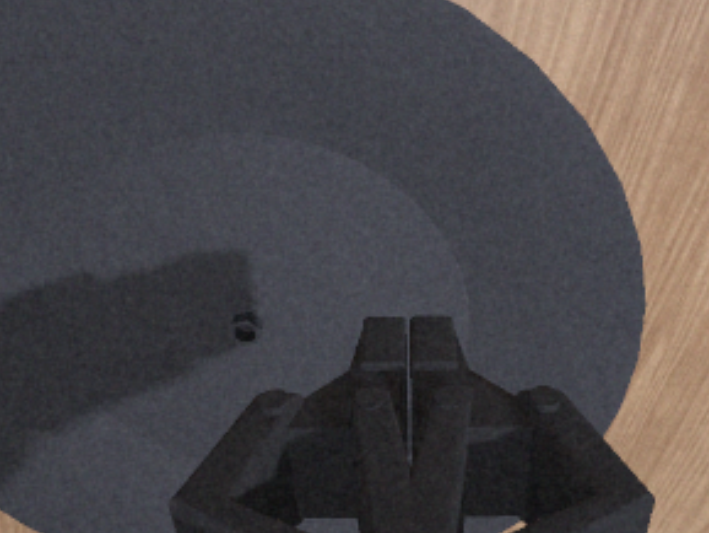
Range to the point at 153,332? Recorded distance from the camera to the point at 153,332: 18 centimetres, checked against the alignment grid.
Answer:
18 centimetres.
